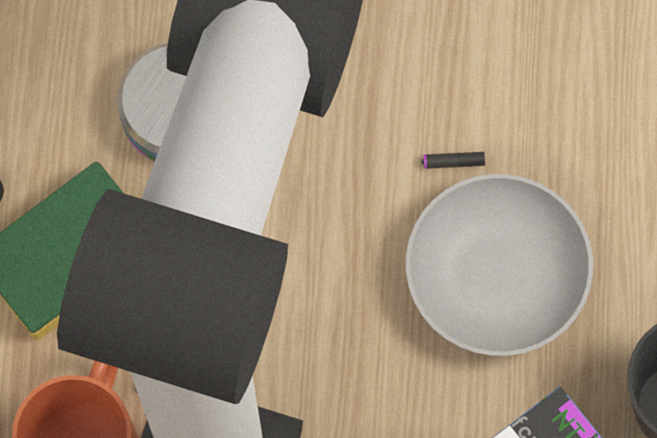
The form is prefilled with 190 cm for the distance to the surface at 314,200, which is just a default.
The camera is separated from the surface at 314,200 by 192 cm.
